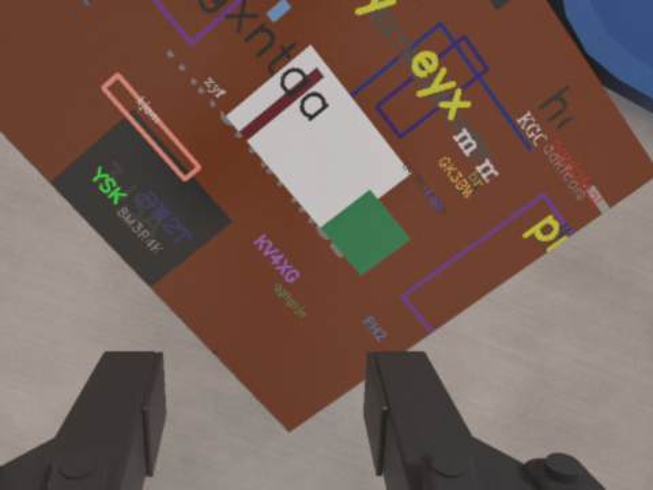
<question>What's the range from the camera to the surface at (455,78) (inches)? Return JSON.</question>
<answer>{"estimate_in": 7}</answer>
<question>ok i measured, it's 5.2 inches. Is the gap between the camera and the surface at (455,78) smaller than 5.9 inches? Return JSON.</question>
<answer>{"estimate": true}</answer>
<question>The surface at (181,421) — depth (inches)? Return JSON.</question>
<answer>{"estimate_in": 7.4}</answer>
